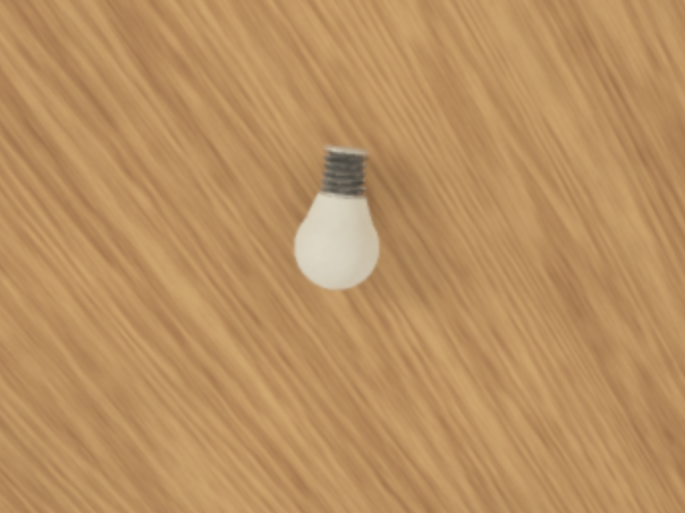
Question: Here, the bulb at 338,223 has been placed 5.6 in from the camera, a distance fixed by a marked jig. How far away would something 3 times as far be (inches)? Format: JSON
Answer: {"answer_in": 16.8}

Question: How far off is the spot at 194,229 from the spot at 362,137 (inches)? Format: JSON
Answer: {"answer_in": 1.6}

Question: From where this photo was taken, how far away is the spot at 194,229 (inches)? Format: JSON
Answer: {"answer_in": 6.2}

